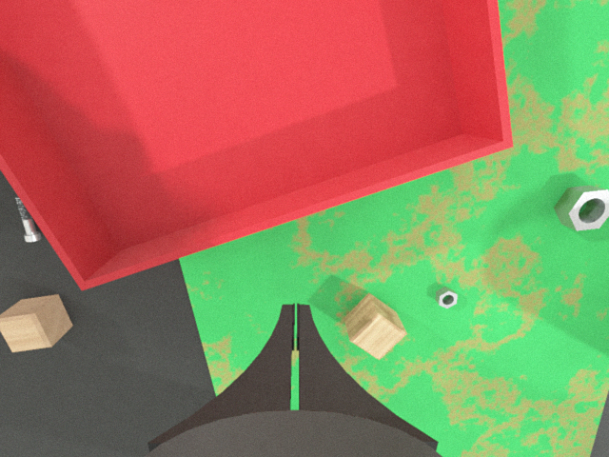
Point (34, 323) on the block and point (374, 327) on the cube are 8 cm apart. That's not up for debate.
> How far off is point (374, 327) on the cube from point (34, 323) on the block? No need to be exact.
8 cm
